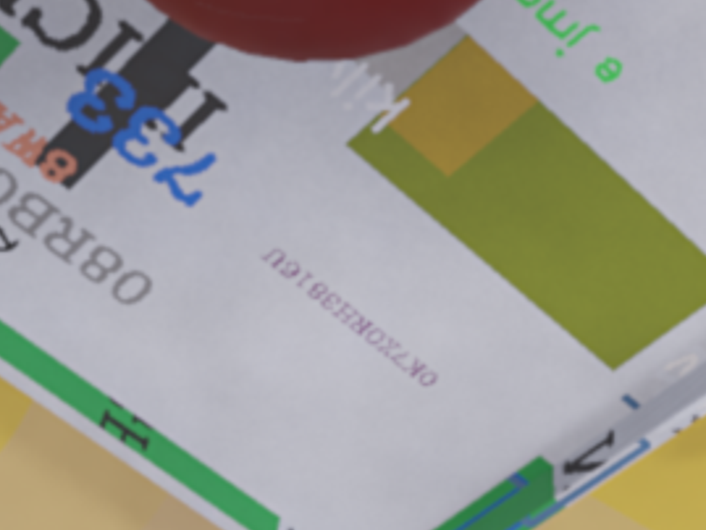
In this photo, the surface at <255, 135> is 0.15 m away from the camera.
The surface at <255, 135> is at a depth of 0.15 m.
